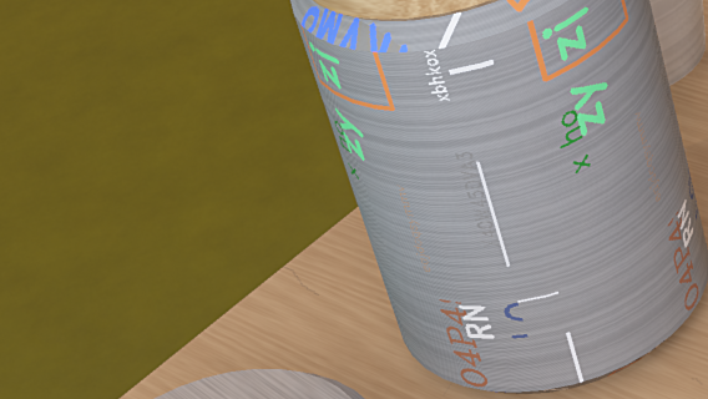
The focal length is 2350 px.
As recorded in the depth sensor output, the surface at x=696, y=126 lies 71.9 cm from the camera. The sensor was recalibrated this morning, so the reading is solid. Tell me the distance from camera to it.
71.9 cm
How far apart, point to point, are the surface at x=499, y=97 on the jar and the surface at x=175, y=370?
roughly 16.3 cm
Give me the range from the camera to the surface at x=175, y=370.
roughly 69 cm
